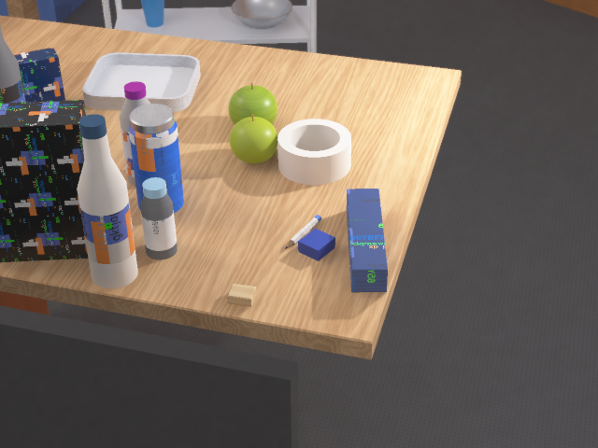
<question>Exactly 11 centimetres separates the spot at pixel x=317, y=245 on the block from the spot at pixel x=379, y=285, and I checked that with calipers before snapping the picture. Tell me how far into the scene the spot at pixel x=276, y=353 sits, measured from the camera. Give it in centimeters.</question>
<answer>Around 235.7 centimetres</answer>
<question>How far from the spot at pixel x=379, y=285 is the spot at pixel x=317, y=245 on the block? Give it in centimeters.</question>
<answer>11 centimetres</answer>
